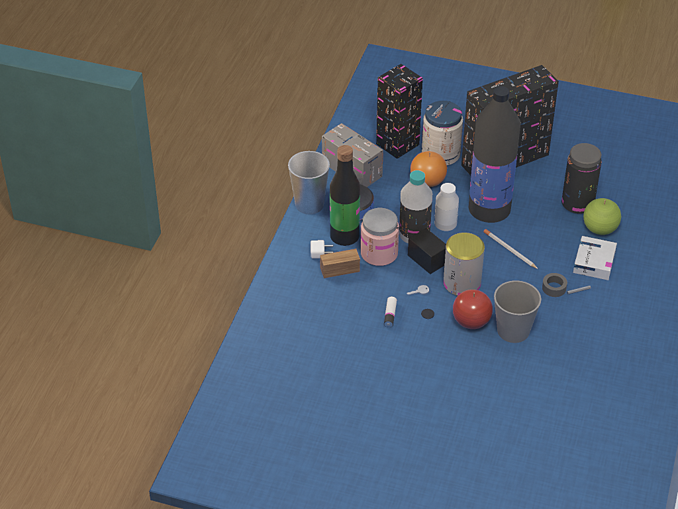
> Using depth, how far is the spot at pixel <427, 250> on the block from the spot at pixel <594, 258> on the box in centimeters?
Around 33 centimeters, point to point.
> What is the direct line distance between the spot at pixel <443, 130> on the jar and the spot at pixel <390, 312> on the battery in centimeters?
Estimated: 46 centimeters.
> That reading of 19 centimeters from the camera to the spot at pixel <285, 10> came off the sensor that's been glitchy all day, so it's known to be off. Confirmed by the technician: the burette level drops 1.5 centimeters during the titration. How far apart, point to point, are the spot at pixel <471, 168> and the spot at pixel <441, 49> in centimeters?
That's roughly 195 centimeters.
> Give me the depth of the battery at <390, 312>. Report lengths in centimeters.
The battery at <390, 312> sits about 285 centimeters away.
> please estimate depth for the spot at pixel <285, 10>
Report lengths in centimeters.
I'd say 505 centimeters.
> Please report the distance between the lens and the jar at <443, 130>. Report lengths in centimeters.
It's roughly 310 centimeters from the lens.
